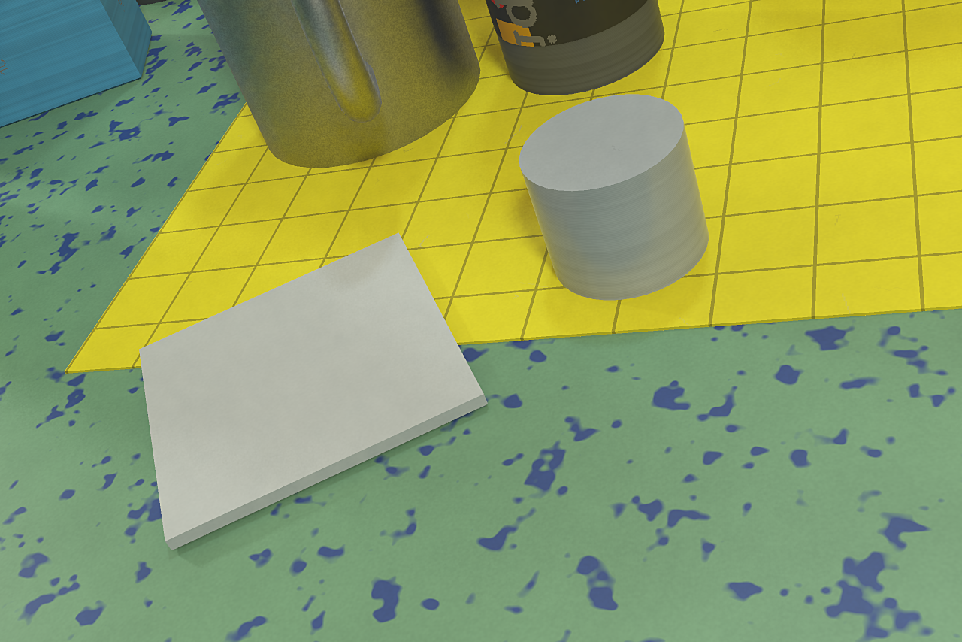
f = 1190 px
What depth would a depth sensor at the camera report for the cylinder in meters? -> 0.229 m from the camera.
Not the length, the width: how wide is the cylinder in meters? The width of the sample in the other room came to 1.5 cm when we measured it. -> roughly 0.033 m
